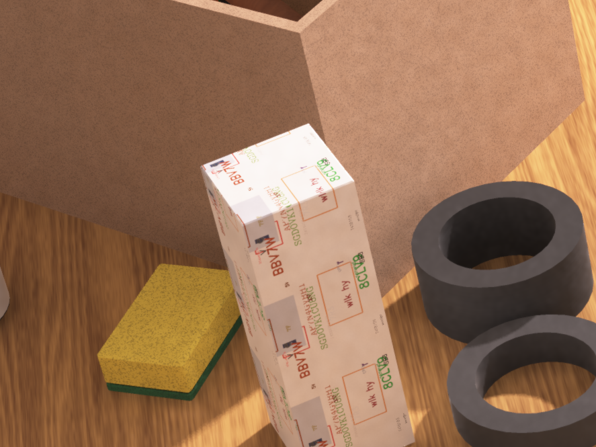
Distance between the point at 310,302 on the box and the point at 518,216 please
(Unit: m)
Approximately 0.24 meters.
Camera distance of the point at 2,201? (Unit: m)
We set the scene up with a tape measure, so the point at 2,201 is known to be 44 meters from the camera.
Roughly 1.97 meters. The 44 meters figure must have the wrong number or unit.
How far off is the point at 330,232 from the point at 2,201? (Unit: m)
Approximately 0.47 meters.
